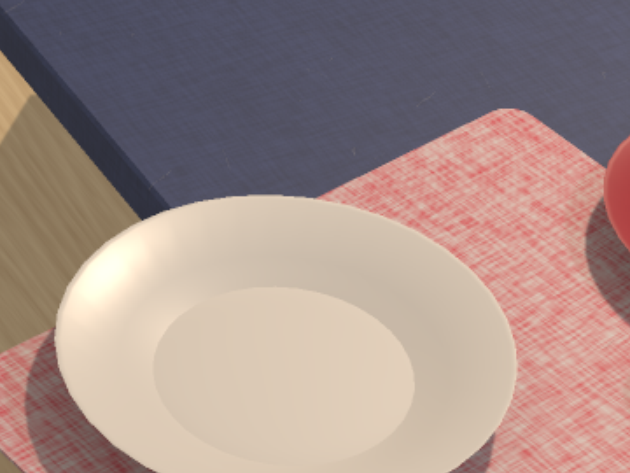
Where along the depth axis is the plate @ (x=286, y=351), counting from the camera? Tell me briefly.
Depth: 1.34 metres.
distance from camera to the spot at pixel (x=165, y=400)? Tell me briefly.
Around 1.31 metres.
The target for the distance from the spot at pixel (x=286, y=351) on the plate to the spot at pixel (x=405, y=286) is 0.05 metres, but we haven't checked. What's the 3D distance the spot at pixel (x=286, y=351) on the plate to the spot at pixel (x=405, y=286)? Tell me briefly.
About 0.07 metres.
